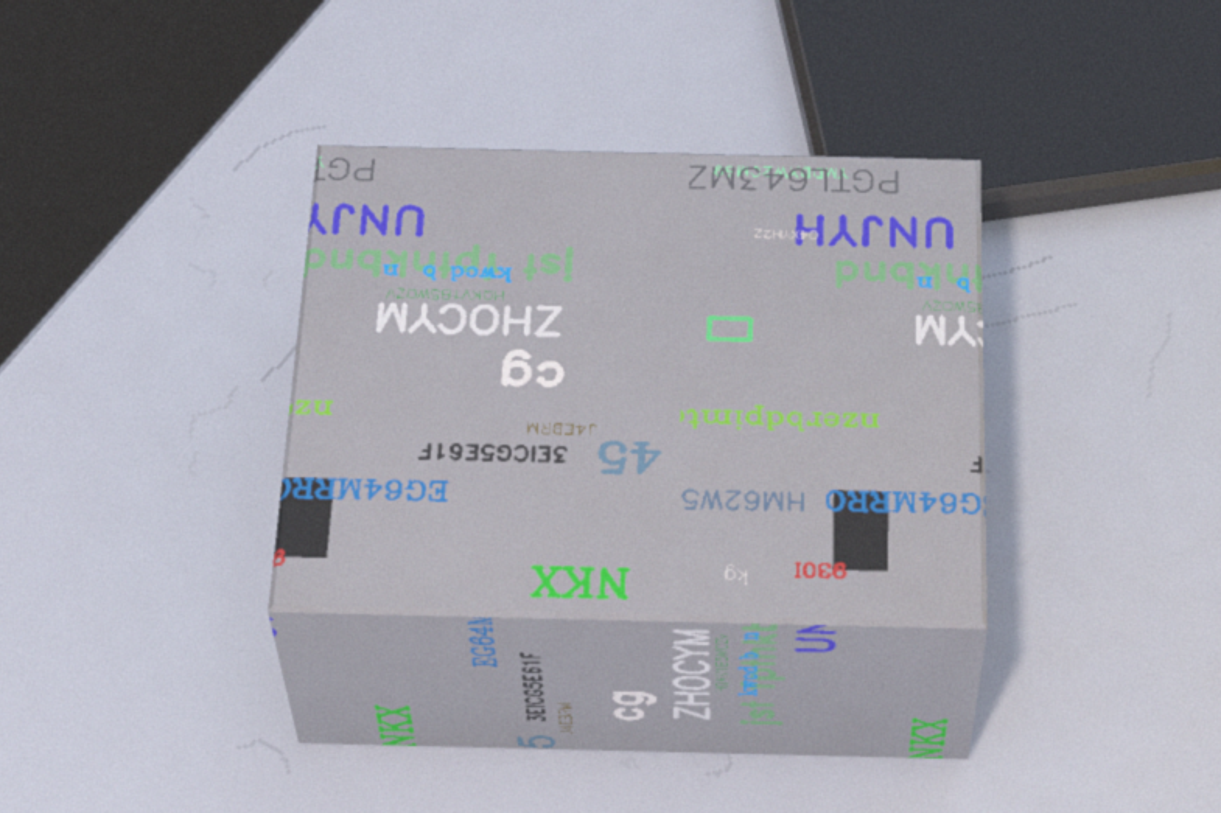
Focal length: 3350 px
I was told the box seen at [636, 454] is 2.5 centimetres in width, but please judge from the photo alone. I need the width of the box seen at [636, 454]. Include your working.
Depth: about 48.8 cm
Edges: (287, 443), (984, 459)
Apparent size = sqrt((984 - 287)^2 + (459 - 443)^2) = 697 px
True size = depth * apparent size / focal length = 48.8 * 697 / 3350 = 10.2 cm
